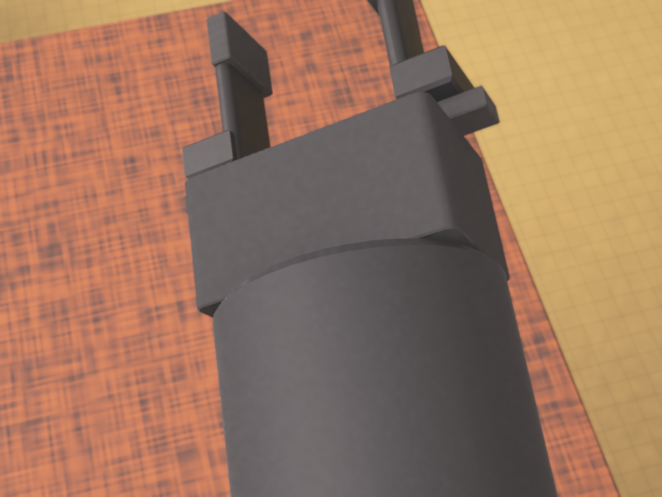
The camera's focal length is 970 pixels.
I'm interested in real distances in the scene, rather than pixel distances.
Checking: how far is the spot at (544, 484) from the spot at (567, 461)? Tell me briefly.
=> 29.6 centimetres
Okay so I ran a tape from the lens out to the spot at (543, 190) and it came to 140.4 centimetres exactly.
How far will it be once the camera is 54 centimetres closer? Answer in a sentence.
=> It works out to 86.4 centimetres.
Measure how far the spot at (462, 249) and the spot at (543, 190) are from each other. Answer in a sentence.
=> It comes to 122 centimetres.
